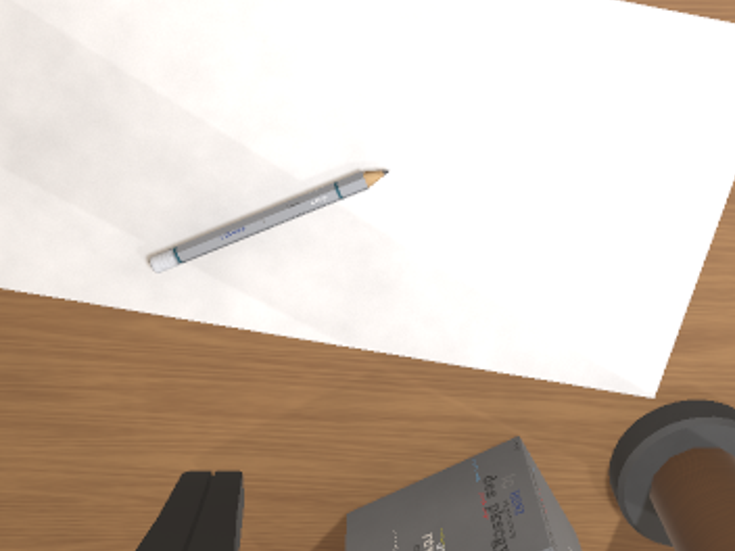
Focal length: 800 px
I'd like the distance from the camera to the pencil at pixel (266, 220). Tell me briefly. 403 mm from the camera.
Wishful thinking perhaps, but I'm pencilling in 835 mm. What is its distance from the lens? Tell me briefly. 403 mm or so.
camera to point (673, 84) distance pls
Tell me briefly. 383 mm from the camera.
